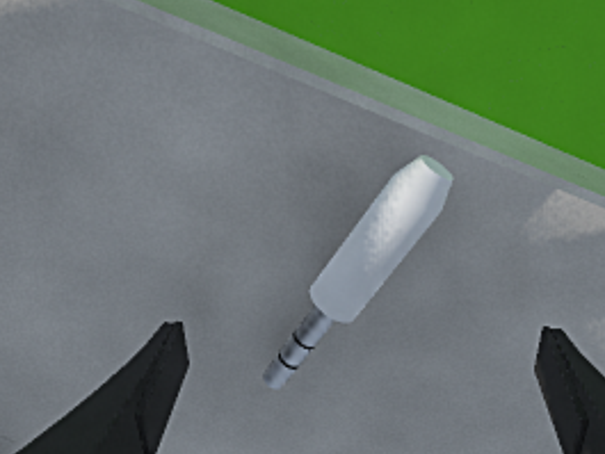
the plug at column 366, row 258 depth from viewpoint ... 12.9 cm.
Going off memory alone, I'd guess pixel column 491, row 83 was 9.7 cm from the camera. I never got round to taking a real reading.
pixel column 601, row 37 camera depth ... 99.3 cm.
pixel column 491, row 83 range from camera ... 104.8 cm.
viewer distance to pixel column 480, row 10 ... 99.1 cm.
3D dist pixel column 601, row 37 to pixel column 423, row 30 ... 31.1 cm.
